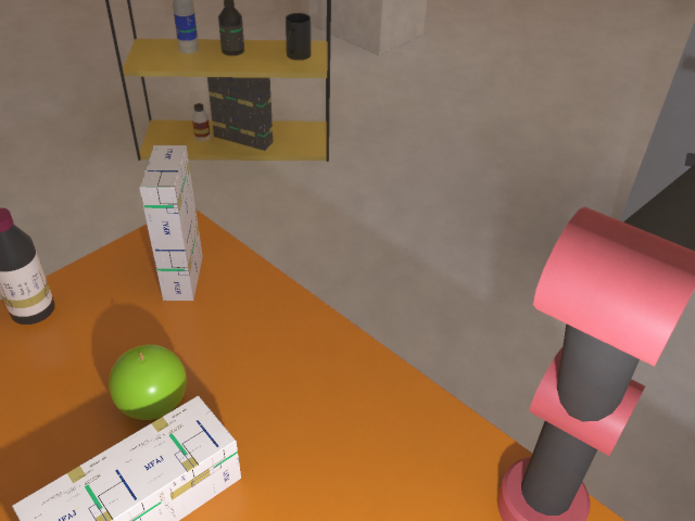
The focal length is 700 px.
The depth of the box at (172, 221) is 0.82 m.
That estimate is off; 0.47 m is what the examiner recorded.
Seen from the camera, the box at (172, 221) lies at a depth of 0.47 m.
